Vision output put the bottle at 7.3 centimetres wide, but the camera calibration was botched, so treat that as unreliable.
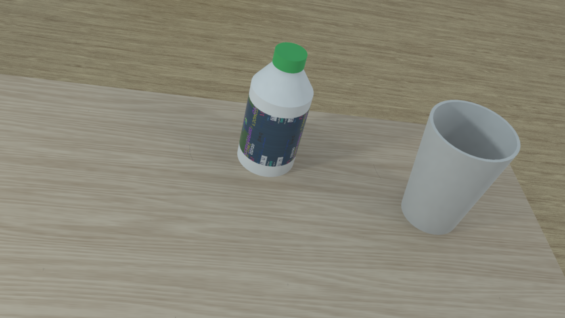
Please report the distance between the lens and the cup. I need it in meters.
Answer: That's 0.509 metres.
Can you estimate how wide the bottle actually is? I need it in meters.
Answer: I'd put it at 0.057 metres.
